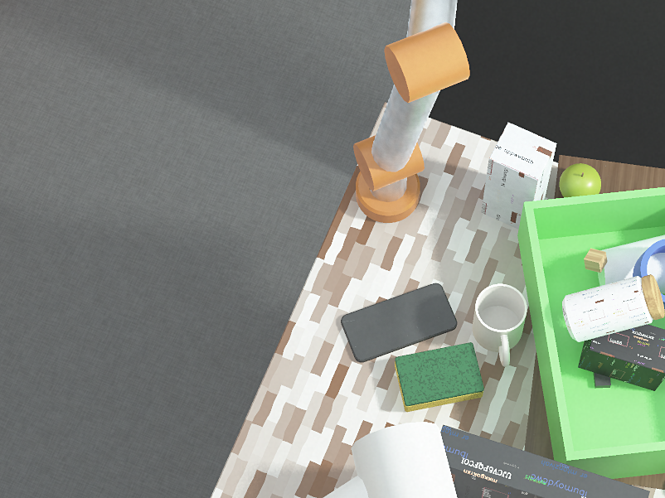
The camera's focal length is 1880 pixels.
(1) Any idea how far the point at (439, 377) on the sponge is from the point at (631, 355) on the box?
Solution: 27 centimetres.
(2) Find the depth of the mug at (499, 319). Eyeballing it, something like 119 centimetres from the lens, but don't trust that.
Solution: 271 centimetres.
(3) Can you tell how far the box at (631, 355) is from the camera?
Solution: 260 centimetres.
